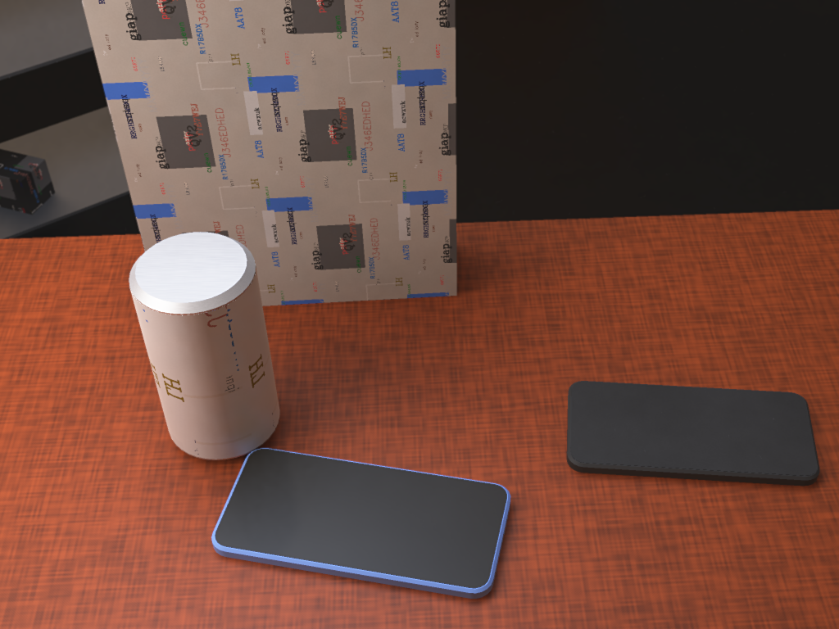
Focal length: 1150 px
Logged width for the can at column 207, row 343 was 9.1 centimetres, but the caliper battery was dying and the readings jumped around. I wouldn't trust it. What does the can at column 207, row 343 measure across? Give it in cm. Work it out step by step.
Depth ≈ 62.3 cm
Opposite edges: (150, 360), (266, 331)
Apparent size = sqrt((266 - 150)^2 + (360 - 331)^2) = 120 px
Physical size = depth * apparent size / focal length = 62.3 * 120 / 1150 = 6.5 cm
